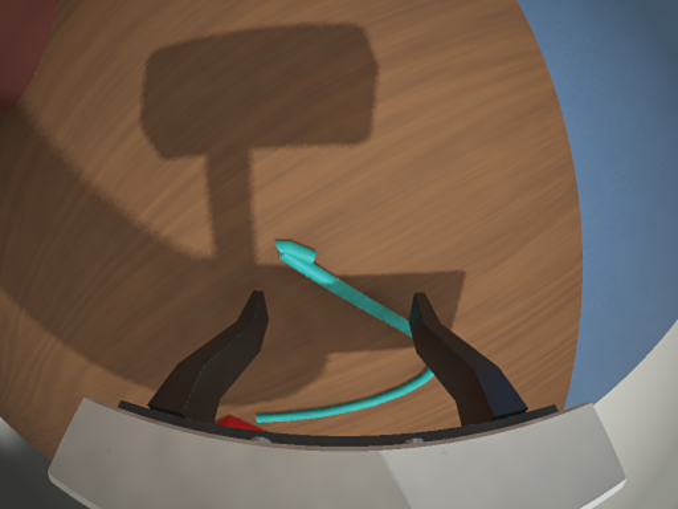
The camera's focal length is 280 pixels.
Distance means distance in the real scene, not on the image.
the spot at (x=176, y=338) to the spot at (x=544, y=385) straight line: 28cm.
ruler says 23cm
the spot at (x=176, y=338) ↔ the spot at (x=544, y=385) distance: 23cm.
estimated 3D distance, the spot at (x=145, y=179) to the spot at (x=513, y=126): 12cm.
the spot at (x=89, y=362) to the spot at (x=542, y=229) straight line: 24cm.
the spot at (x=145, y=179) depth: 8cm.
